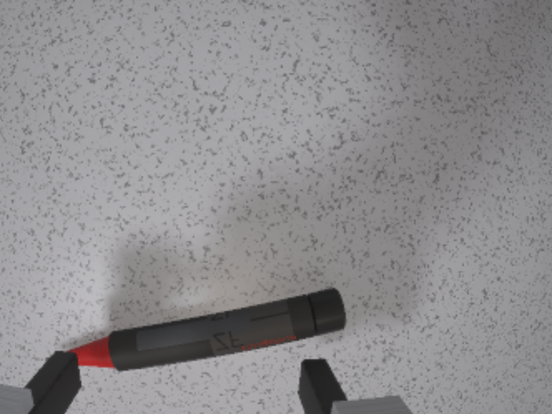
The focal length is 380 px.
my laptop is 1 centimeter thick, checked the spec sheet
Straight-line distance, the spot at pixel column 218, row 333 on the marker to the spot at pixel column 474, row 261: 12 centimeters.
